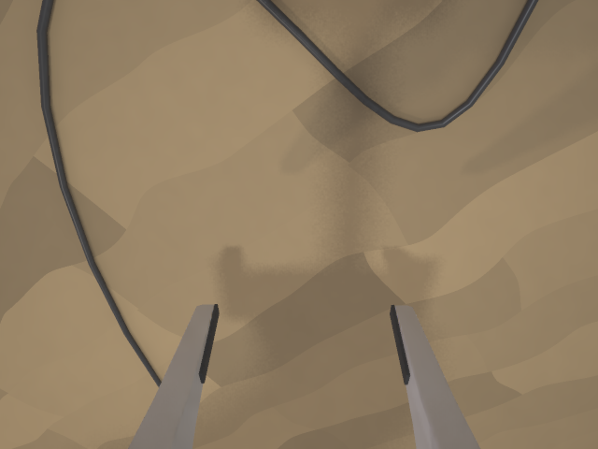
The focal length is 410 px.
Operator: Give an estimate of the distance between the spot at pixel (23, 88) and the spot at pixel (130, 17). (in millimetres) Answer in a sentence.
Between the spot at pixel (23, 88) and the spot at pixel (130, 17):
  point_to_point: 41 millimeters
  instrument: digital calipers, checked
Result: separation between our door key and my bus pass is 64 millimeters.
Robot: The segment joining the spot at pixel (23, 88) and the spot at pixel (130, 17) has a length of 41 mm.
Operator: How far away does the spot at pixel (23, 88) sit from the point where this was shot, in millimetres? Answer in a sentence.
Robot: The spot at pixel (23, 88) has a depth from the camera of 122 mm.
